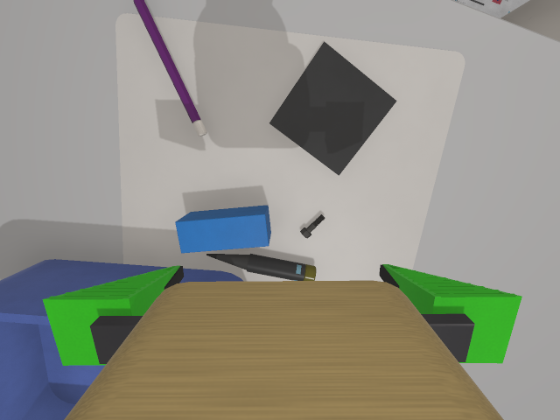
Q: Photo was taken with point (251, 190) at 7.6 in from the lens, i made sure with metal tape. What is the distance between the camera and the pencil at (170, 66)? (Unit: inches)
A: The camera is 6.6 in from the pencil at (170, 66).
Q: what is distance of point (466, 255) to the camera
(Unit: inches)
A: It's 7.9 in away.
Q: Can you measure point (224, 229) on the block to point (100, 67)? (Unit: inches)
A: Straight line: 5.5 in.
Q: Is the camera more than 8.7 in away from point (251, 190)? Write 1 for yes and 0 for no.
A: 0
